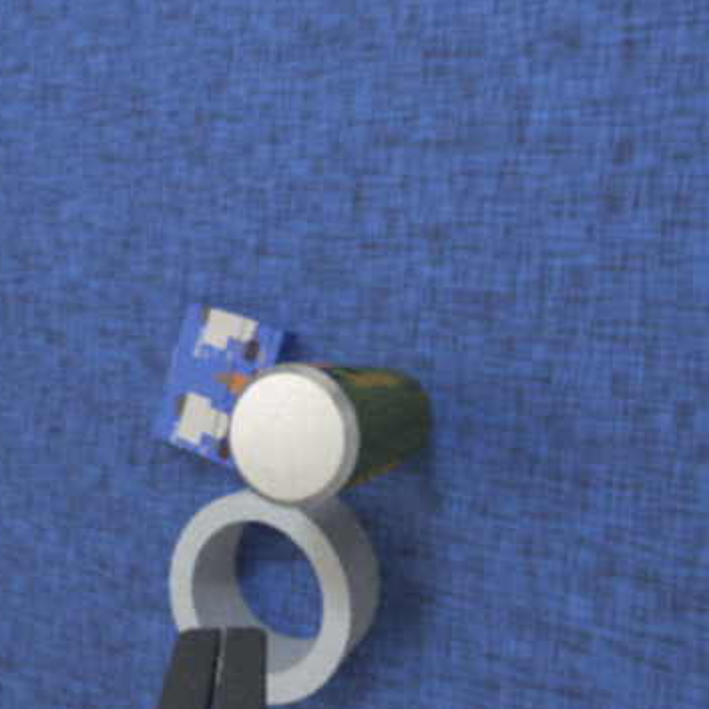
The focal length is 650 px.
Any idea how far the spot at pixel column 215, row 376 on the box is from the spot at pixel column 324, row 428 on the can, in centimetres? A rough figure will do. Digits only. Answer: 16
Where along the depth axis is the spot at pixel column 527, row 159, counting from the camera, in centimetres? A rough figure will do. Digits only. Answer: 34
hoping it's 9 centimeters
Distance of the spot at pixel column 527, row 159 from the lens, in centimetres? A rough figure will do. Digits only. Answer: 34
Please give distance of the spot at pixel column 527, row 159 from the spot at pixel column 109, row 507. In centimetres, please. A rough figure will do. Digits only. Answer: 33
